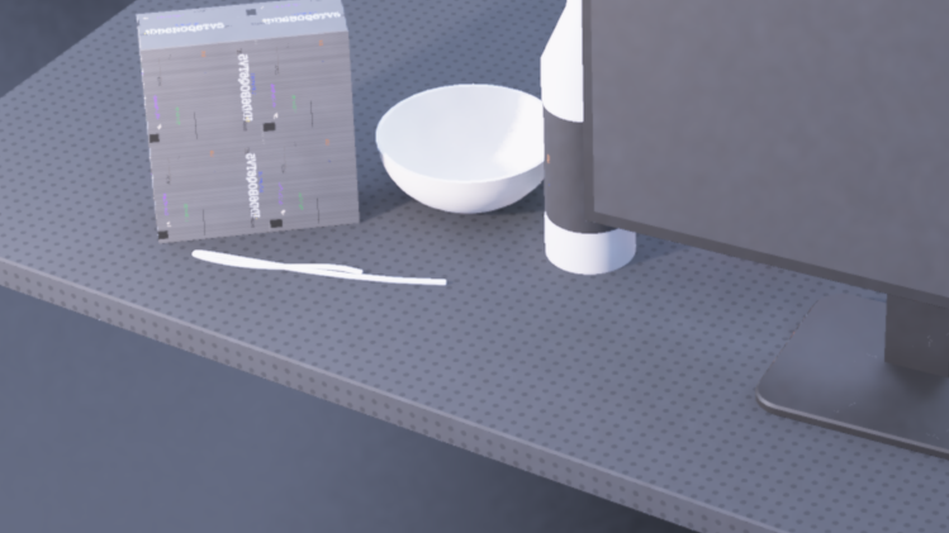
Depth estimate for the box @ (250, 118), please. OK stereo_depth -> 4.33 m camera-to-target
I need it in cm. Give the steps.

Depth ≈ 433.0 cm (your figure)
So the depth is 433.0 cm.
